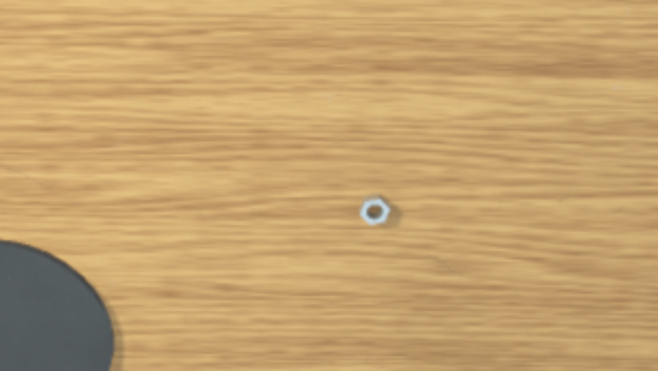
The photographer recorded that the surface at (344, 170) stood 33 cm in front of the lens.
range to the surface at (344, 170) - 33 cm.
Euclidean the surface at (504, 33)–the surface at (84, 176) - 14.2 cm.
